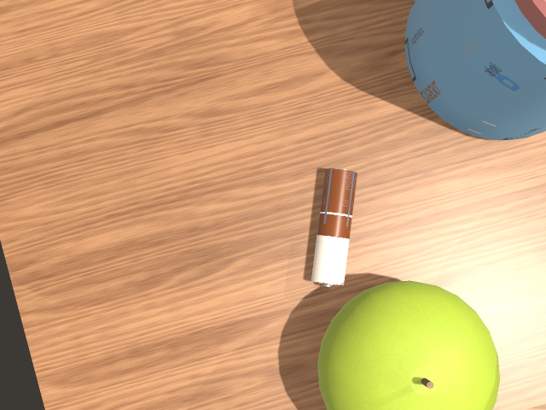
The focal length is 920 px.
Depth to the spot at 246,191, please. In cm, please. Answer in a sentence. The z-distance from the camera to the spot at 246,191 is 40.9 cm.
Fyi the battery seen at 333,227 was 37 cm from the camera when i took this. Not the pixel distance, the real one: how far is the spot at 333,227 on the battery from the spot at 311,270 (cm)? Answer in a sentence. The distance from the spot at 333,227 on the battery to the spot at 311,270 is 2.3 cm.
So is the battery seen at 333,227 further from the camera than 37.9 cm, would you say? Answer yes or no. no
